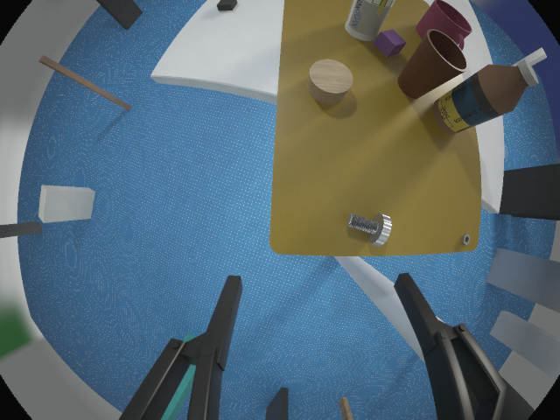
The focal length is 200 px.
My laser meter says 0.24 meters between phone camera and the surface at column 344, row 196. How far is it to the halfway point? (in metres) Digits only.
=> 0.12
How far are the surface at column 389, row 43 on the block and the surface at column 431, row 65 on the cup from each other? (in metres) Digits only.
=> 0.1
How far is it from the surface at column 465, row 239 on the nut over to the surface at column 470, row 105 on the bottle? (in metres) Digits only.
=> 0.204
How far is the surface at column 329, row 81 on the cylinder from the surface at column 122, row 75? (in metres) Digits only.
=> 2.076
